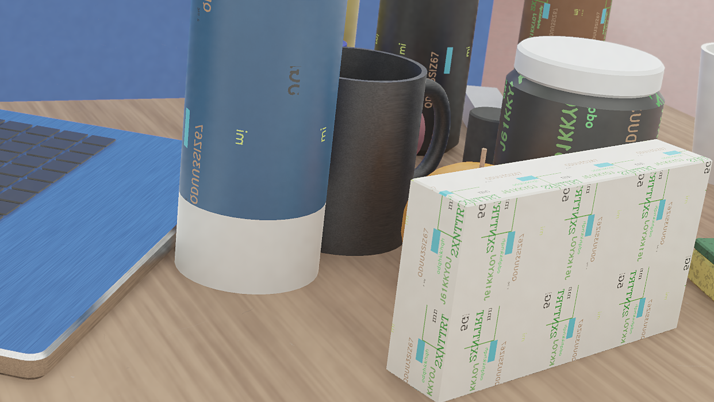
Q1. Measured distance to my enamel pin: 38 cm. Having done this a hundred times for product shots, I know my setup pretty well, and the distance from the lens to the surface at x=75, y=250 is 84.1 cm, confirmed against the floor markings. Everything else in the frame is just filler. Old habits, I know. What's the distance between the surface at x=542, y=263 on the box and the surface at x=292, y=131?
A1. roughly 18.6 cm

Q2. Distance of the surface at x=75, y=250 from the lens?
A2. 84.1 cm

